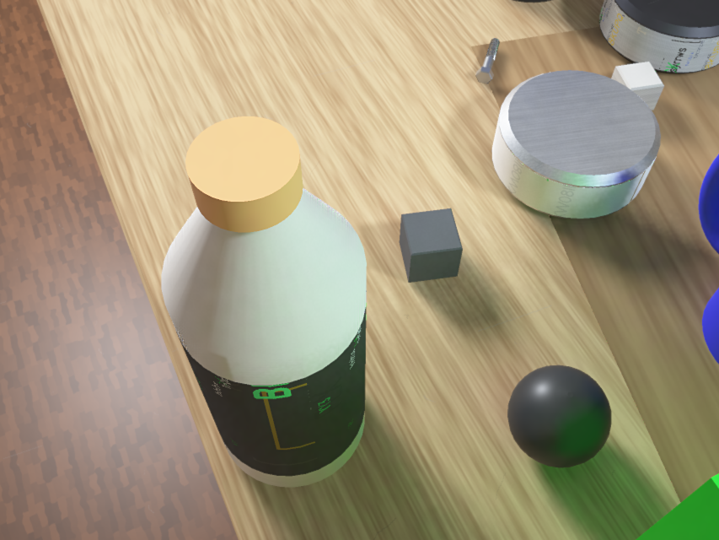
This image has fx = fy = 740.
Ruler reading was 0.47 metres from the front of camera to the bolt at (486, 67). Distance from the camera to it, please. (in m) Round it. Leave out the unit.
0.47

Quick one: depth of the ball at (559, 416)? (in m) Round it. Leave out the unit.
0.31

